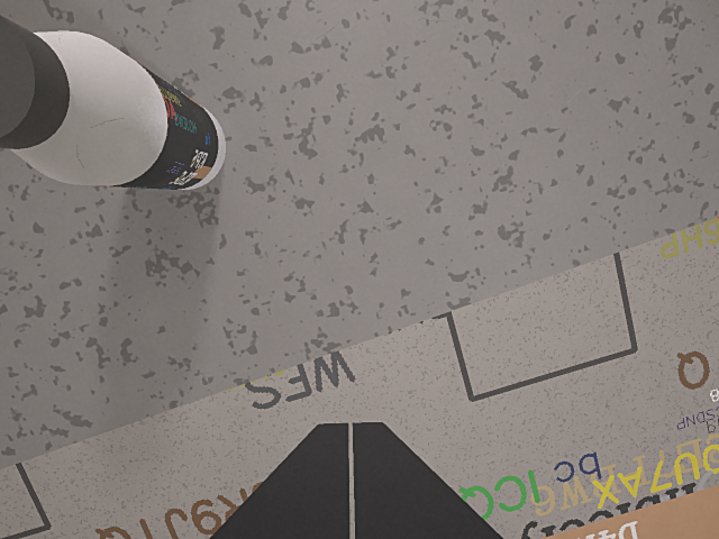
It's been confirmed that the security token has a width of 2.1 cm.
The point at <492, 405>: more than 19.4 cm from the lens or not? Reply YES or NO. YES
